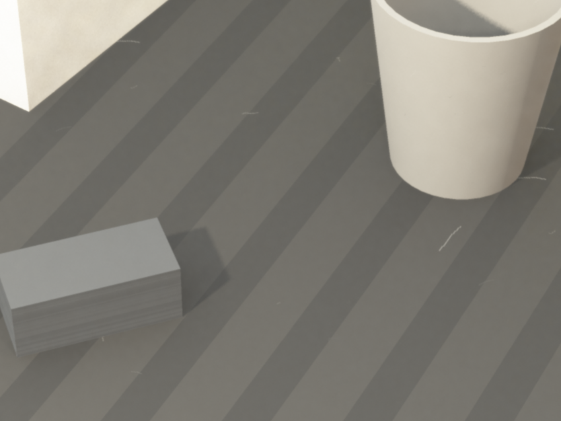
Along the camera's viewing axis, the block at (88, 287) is 28 in out.
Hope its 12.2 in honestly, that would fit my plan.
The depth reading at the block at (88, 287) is 28 in.
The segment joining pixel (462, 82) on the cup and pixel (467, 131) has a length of 1.1 in.
